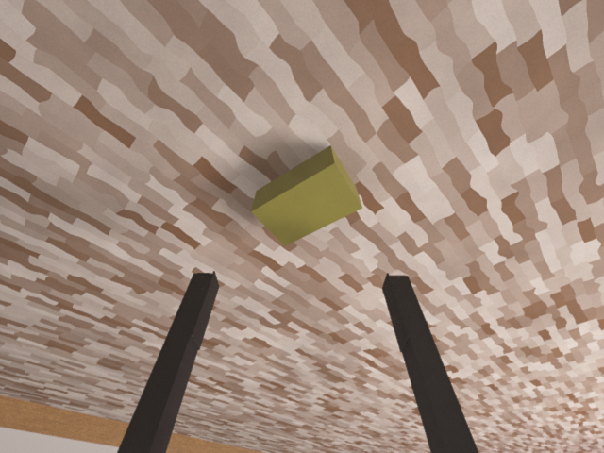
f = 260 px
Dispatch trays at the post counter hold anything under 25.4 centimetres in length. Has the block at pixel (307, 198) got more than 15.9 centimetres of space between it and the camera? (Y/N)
N.
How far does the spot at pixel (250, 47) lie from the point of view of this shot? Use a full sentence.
The spot at pixel (250, 47) is at a depth of 11.4 centimetres.
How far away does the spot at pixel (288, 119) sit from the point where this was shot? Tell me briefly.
The spot at pixel (288, 119) sits 13.3 centimetres from the camera.
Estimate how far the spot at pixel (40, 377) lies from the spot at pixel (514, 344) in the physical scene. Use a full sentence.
The vector from the spot at pixel (514, 344) to the spot at pixel (40, 377) has a length of 56.7 centimetres.
